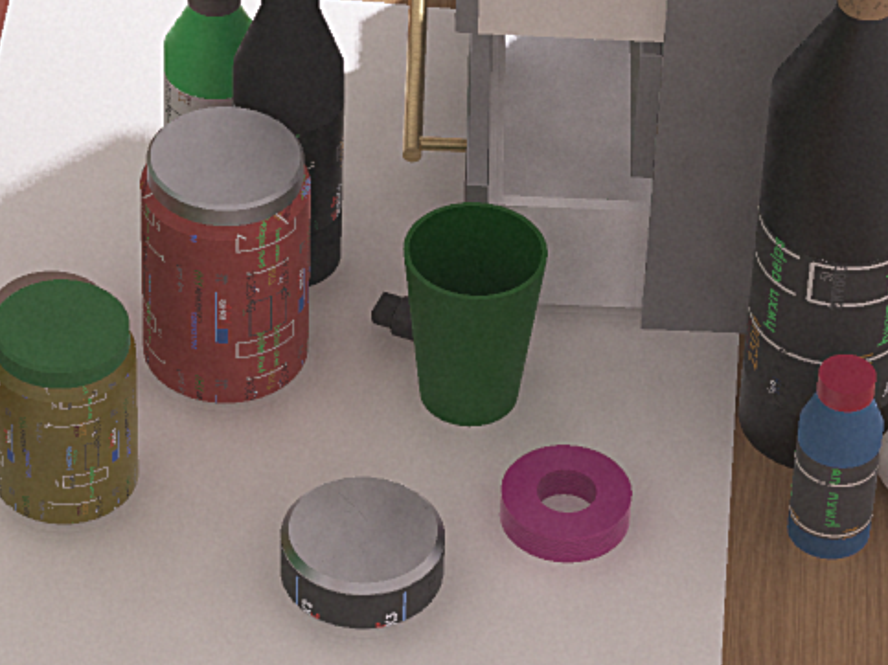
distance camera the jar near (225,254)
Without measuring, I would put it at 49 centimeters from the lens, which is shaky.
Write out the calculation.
Real size ≈ 16.1 cm
Edge pixels: (225, 107), (225, 403)
Size in pixels = 403 - 107 = 296 px
Focal length ≈ 4860 px
Distance = focal length × real size / size in pixels = 4860 × 16.1 / 296 = 264.3 cm
